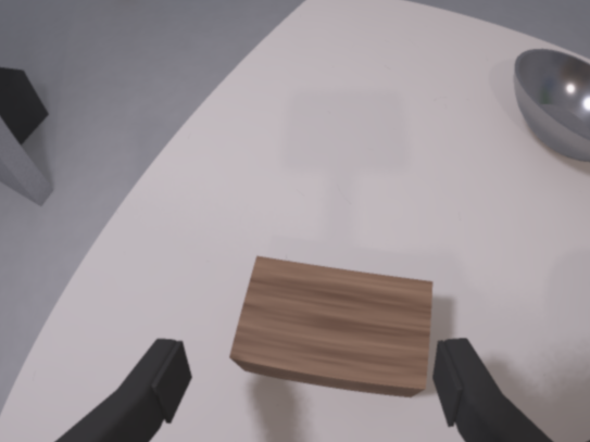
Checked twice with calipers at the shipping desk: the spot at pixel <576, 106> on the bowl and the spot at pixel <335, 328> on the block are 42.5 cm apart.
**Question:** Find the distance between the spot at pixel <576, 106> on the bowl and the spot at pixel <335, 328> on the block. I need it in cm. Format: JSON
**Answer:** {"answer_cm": 42.5}

